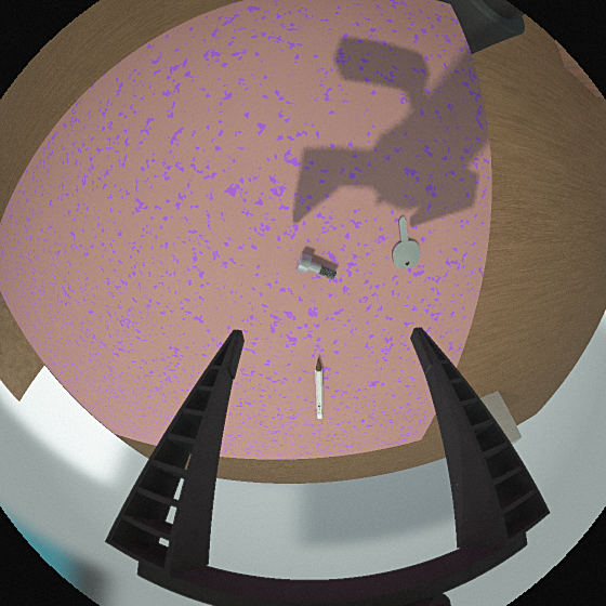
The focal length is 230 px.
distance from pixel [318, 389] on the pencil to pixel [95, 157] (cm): 35.5
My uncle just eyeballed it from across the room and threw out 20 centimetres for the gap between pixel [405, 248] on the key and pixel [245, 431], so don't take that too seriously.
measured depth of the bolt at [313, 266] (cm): 17.3
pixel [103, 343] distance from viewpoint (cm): 24.8
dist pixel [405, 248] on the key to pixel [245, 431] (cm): 38.3
